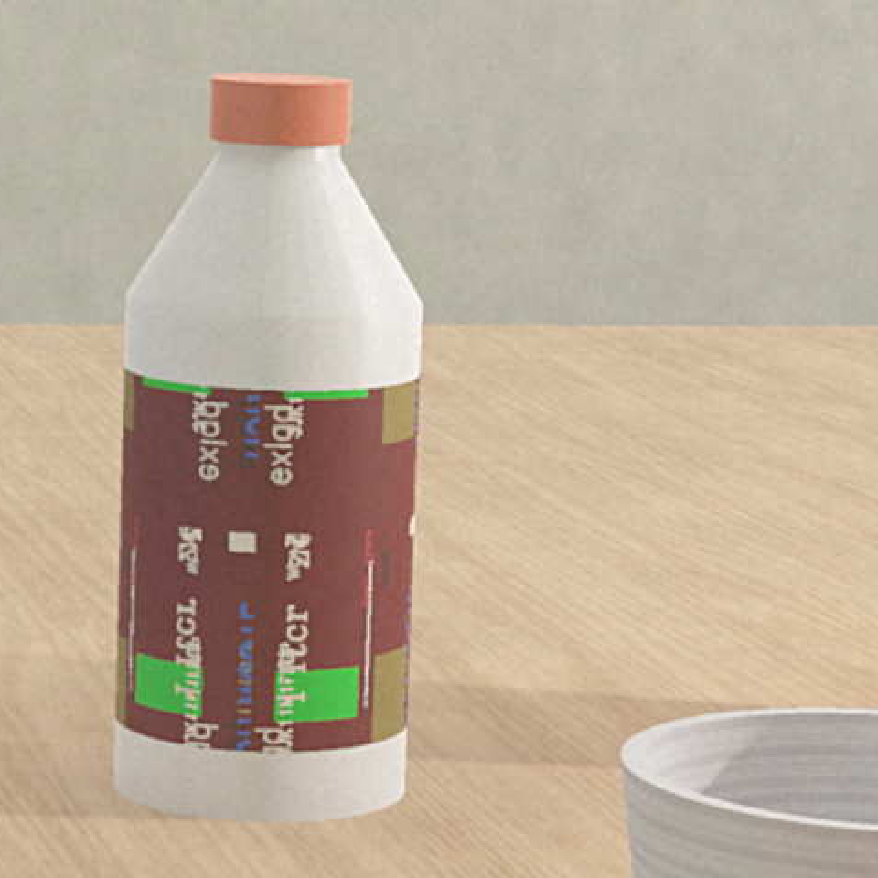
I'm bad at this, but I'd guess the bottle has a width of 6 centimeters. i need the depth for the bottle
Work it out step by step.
True size ≈ 6.2 cm
Edge pixels: (123, 443), (415, 453)
Apparent size = sqrt((415 - 123)^2 + (453 - 443)^2) = 292 px
Focal length ≈ 3900 px
Depth = focal length * true size / apparent size = 3900 * 6.2 / 292 = 82.8 cm
